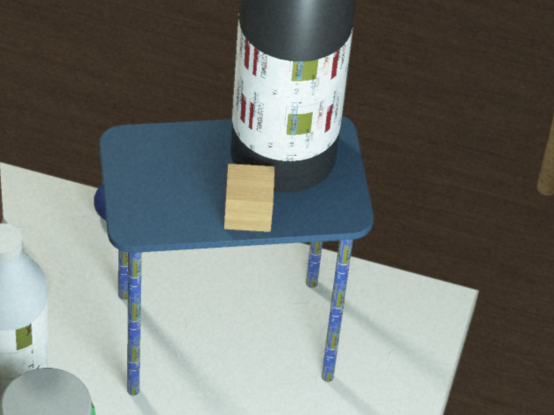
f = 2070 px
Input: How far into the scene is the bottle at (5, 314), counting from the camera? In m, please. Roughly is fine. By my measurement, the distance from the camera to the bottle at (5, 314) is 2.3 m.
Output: 2.3
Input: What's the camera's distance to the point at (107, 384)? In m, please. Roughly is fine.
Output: 2.5
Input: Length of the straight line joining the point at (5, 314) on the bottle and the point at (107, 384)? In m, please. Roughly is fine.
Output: 0.2
